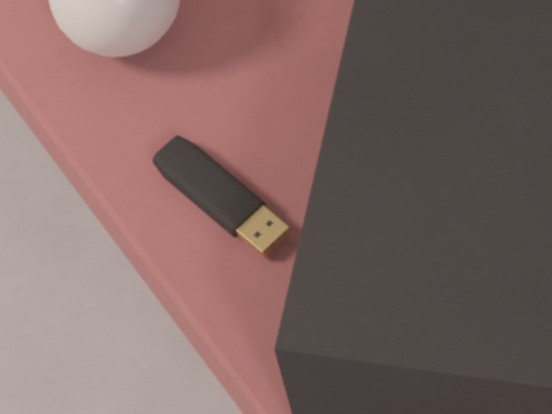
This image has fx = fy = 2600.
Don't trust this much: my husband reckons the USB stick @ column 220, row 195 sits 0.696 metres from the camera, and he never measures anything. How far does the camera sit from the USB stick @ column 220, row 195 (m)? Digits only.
0.814
